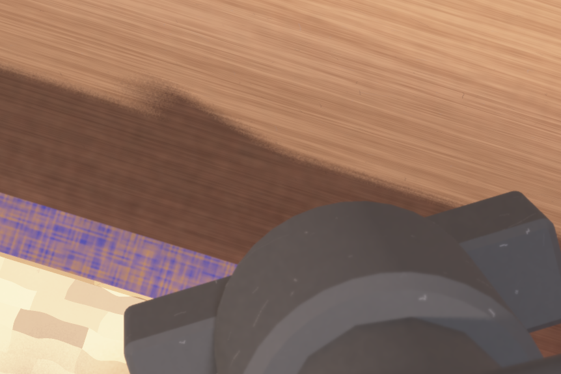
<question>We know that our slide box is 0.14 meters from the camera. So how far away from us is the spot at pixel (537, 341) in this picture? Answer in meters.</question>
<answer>1.34 meters.</answer>
